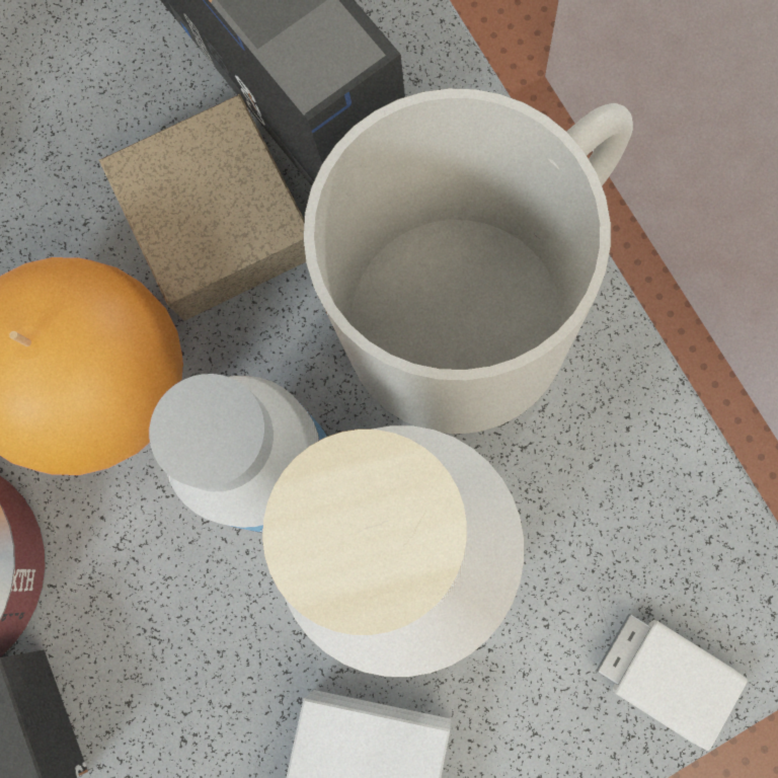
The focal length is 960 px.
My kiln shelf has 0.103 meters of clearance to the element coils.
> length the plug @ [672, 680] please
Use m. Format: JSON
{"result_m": 0.048}
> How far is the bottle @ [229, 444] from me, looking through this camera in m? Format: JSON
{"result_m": 0.25}
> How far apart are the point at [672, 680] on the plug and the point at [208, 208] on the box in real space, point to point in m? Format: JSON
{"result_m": 0.247}
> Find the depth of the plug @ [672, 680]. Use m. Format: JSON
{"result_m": 0.349}
